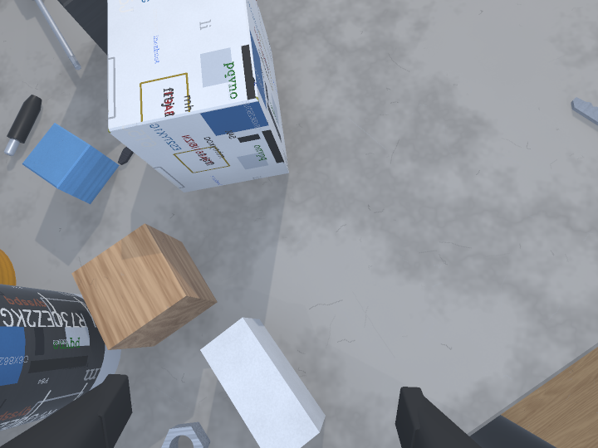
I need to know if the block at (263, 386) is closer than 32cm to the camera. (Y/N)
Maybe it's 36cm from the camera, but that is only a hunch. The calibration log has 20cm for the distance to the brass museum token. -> Y
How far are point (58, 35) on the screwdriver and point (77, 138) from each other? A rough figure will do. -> 10cm
